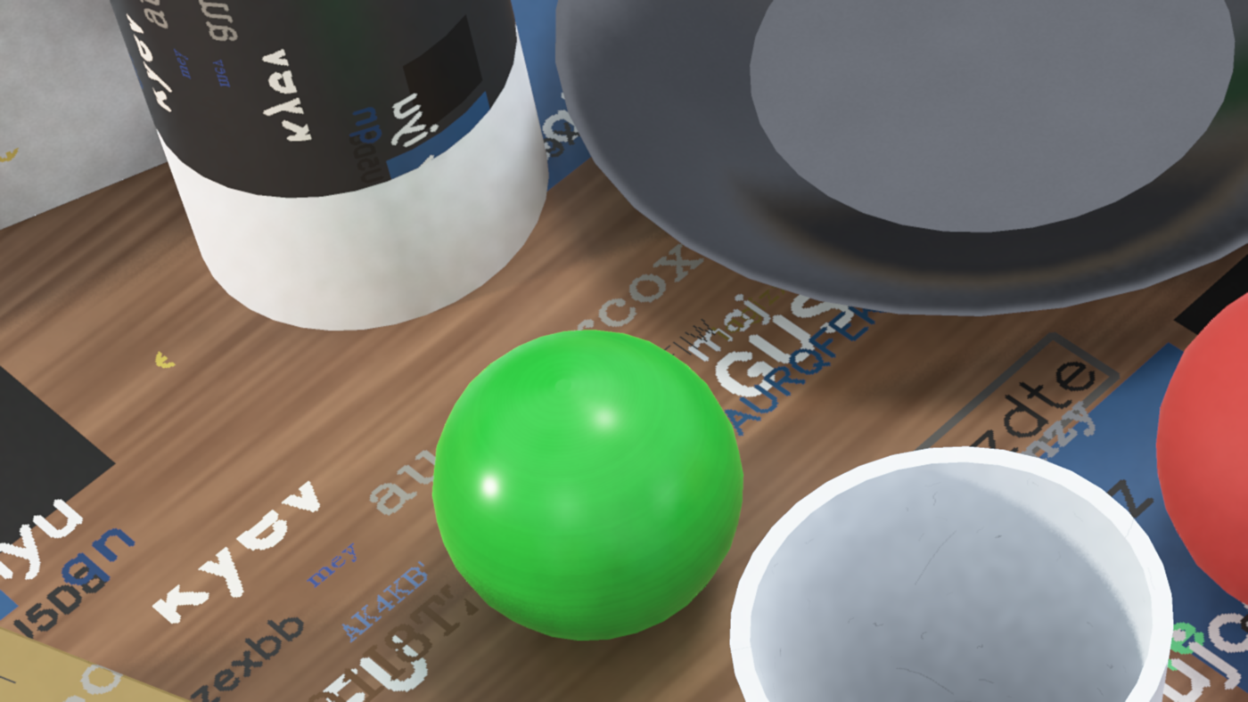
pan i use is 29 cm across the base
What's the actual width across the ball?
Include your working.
Distance from the camera ≈ 60.3 cm
Opposite edges: (436, 519), (738, 450)
Size in pixels = √((738 - 436)² + (519 - 450)²) = 310 px
Focal length ≈ 3350 px
Actual size = distance from the camera × size in pixels / focal length = 60.3 × 310 / 3350 = 5.6 cm
